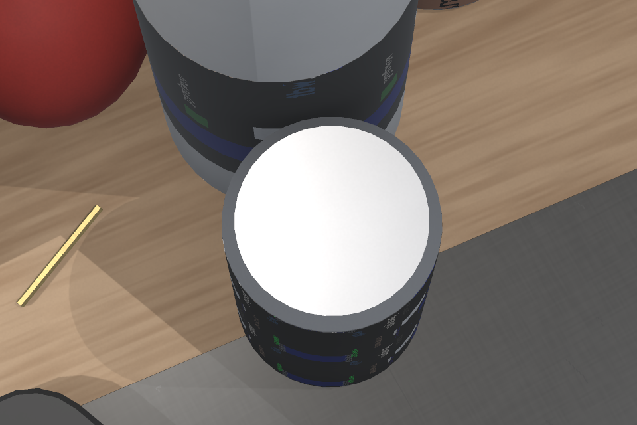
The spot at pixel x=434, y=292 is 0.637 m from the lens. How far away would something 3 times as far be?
1.911 m
